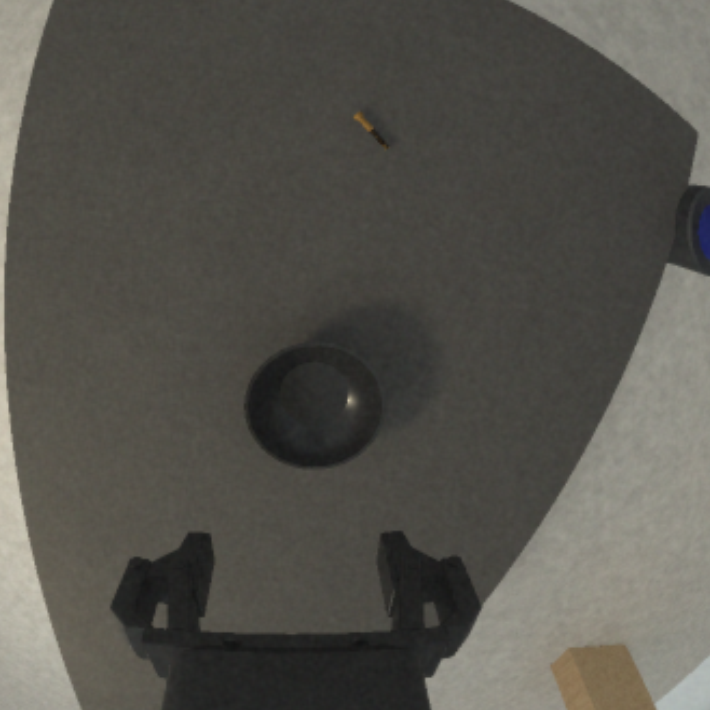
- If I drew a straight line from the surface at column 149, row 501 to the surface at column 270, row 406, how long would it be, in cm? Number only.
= 16.6
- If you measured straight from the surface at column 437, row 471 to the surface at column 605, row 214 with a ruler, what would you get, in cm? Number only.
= 28.4
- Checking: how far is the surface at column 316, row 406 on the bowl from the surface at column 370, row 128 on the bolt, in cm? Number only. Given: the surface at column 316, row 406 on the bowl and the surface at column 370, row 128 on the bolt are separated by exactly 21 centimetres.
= 21
